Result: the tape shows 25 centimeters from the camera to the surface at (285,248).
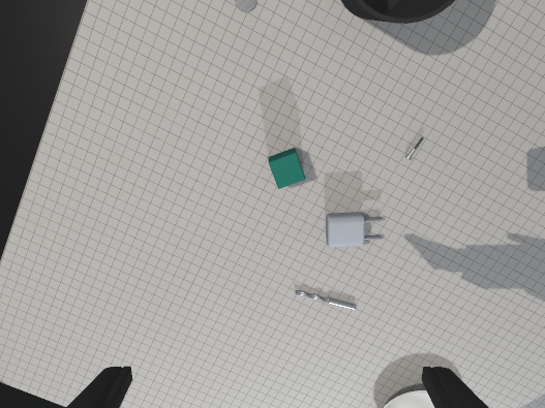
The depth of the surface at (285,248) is 25 centimeters.
